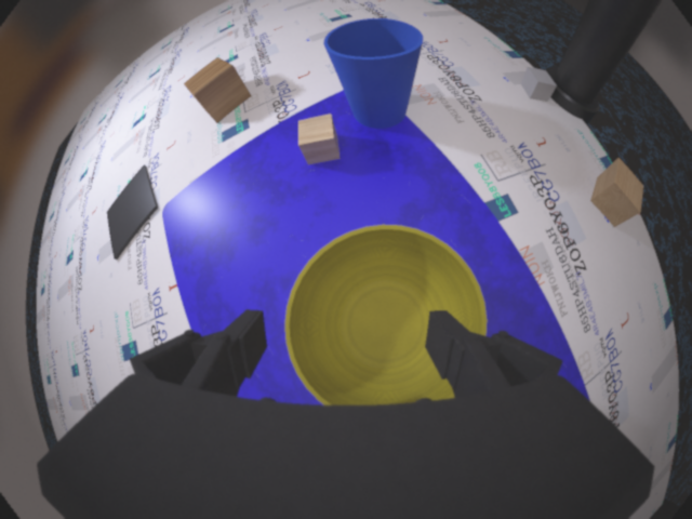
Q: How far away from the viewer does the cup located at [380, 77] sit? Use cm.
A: I'd estimate 15.7 centimetres.
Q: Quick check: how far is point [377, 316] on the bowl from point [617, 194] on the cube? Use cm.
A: Roughly 25.6 centimetres in a straight line.
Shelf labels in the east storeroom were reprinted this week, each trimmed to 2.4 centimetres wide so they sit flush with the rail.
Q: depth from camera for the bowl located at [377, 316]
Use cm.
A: Approximately 18.3 centimetres.
